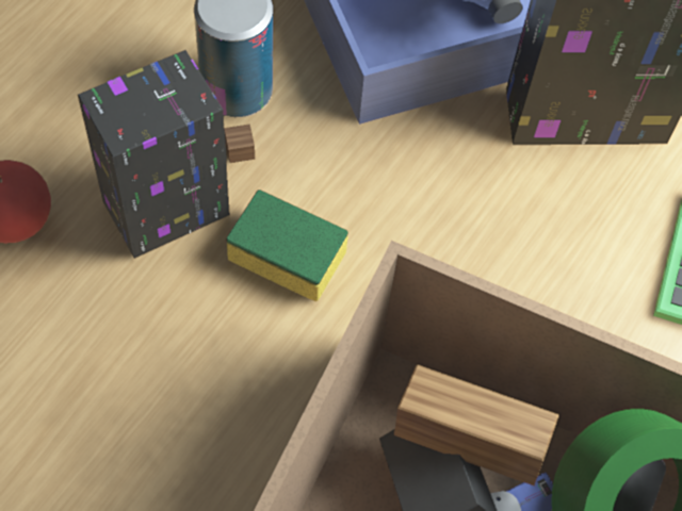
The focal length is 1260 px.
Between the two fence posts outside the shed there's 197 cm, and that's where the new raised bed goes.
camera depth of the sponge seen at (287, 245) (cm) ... 104.9
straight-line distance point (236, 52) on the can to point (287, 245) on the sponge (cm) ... 16.8
